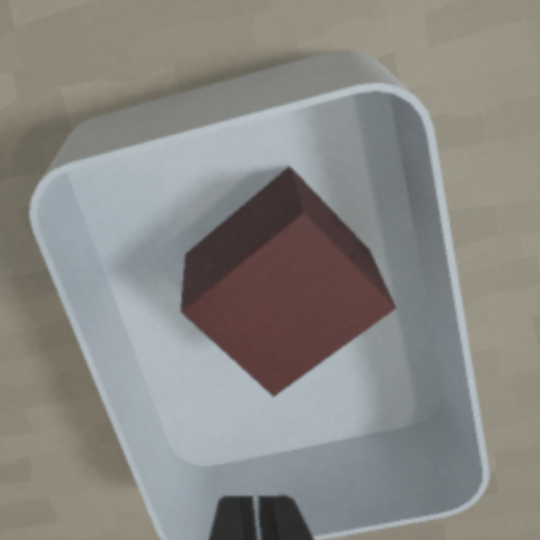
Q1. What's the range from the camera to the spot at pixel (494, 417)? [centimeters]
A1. 31.8 centimeters.

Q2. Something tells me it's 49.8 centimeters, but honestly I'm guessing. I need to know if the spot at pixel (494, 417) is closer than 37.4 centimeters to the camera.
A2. Yes.

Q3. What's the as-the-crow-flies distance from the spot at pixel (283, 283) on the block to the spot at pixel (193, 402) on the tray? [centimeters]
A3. 9.6 centimeters.

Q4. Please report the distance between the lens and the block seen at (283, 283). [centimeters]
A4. 22.8 centimeters.

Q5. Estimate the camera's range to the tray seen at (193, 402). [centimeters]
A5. 30.1 centimeters.

